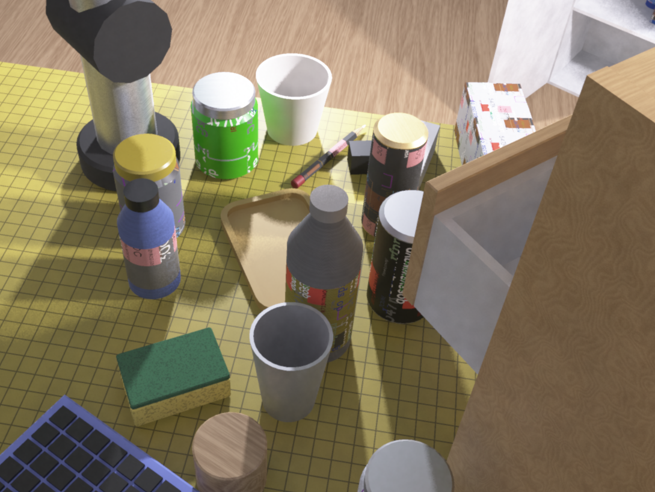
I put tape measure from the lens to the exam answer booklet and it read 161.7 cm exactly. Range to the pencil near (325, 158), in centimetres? approx. 90.4 cm
